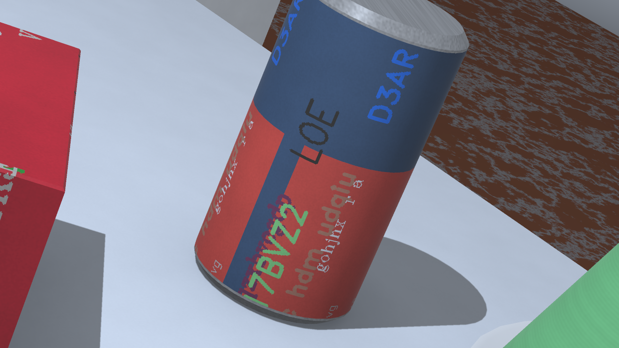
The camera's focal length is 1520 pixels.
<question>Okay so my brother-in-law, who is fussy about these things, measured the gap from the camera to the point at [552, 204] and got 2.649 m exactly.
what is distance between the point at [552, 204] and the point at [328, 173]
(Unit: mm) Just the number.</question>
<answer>2252</answer>
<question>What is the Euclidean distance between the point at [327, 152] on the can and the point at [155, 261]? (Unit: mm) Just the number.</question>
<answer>66</answer>
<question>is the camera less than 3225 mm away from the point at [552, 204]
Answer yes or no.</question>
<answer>Yes.</answer>
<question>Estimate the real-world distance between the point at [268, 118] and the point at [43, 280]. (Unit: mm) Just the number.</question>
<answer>79</answer>
